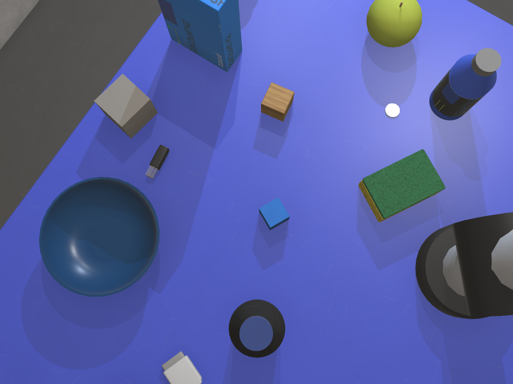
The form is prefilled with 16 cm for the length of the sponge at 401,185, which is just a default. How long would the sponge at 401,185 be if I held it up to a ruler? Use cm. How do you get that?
Depth ≈ 71.5 cm
Opposite edges: (367, 202), (434, 168)
Size in pixels = √((434 − 367)² + (202 − 168)²) = 75 px
Focal length ≈ 540 px
Physical size = depth × size in pixels / focal length = 71.5 × 75 / 540 = 9.9 cm
